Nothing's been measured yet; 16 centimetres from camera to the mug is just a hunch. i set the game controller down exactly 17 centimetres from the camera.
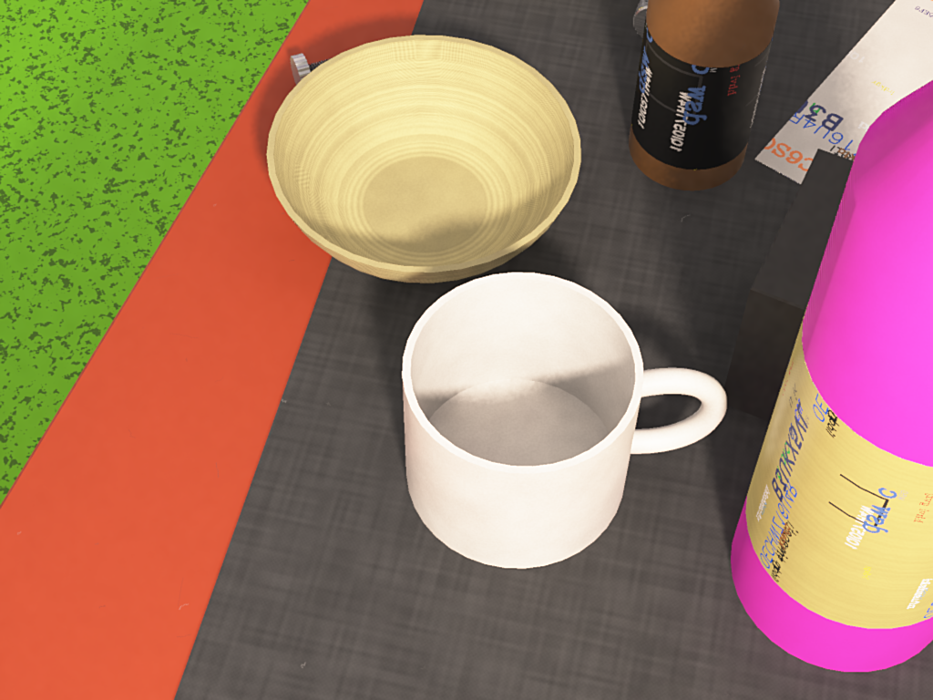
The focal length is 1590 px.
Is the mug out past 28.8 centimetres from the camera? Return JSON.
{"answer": true}

